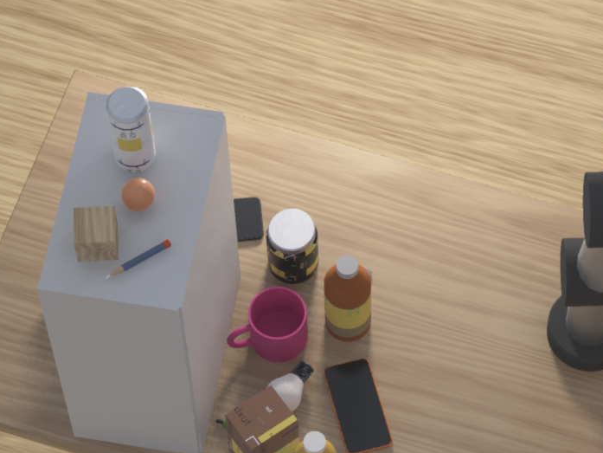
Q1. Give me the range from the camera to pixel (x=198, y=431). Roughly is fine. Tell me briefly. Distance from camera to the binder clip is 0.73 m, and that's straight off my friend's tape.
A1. Measured from the camera, pixel (x=198, y=431) is 3.6 m away.

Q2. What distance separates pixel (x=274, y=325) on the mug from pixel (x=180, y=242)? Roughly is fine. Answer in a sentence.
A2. As the crow flies, pixel (x=274, y=325) on the mug to pixel (x=180, y=242) is 0.5 m.

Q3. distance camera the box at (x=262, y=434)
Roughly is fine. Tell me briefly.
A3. The box at (x=262, y=434) is at a depth of 3.5 m.

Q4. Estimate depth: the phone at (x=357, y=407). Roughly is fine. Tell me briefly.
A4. The camera depth at the phone at (x=357, y=407) is 3.6 m.

